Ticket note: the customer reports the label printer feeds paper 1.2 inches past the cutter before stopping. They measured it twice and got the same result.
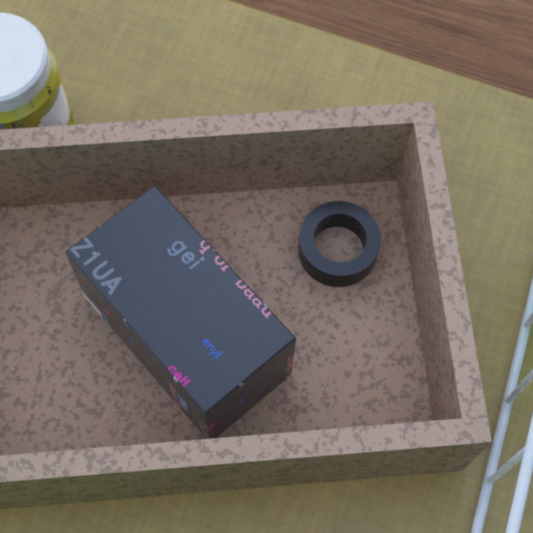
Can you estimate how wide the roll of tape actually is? 1.9 inches
